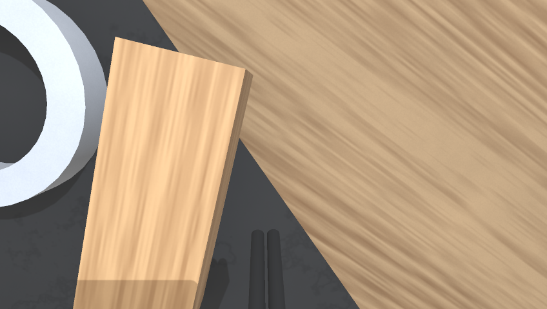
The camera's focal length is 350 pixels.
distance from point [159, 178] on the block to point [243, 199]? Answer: ~70 mm
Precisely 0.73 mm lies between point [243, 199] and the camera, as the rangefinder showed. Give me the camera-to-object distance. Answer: I think there's been a mix-up: it looks like 203 mm, not 0.73 mm.
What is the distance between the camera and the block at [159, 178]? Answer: It's about 141 mm away.
